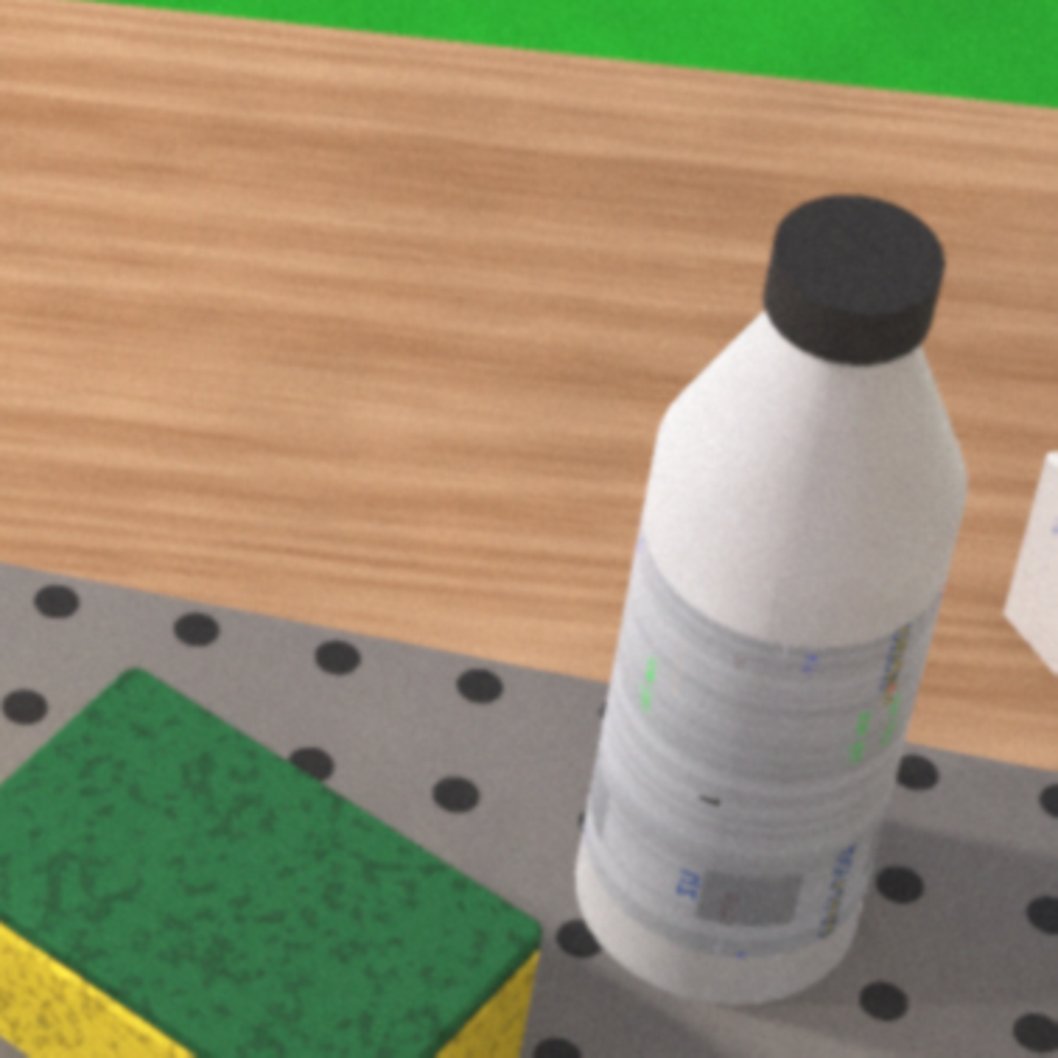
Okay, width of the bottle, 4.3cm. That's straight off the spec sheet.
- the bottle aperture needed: 4.3cm
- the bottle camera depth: 69.3cm
